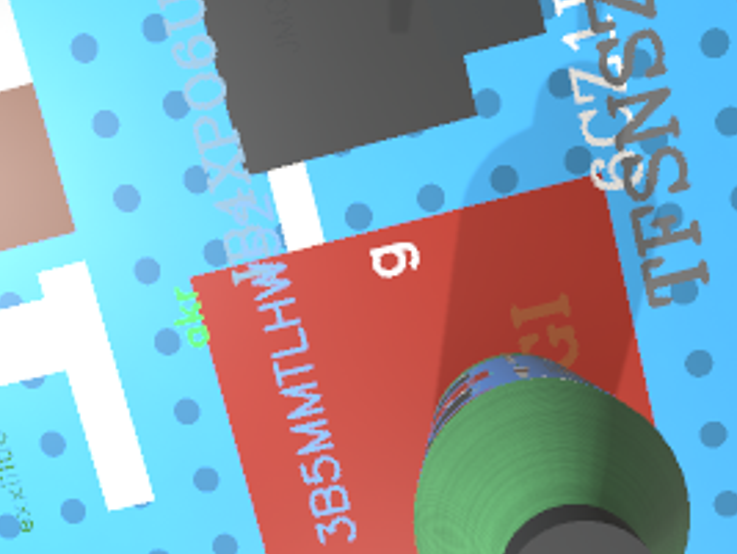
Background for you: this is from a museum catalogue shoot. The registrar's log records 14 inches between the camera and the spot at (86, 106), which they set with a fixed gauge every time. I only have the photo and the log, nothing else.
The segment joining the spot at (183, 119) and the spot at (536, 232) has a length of 6 inches.
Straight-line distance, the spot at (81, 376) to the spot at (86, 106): 4 inches.
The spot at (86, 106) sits 14 inches from the camera.
